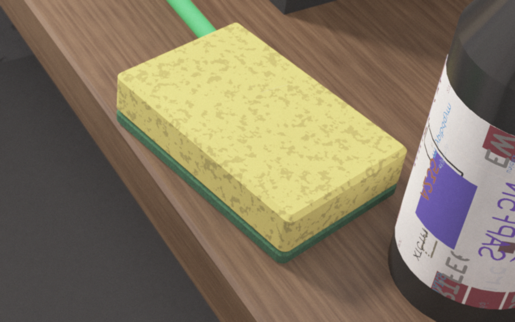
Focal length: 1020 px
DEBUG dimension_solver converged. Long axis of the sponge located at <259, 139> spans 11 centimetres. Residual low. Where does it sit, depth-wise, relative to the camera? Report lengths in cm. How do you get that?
True size ≈ 11.0 cm (given)
Endpoints: (168, 52), (355, 217)
Size in the image = √((355 - 168)² + (217 - 52)²) = 249 px
Distance from the camera = focal length × true size / size in the image = 1020 × 11.0 / 249 = 45.1 cm
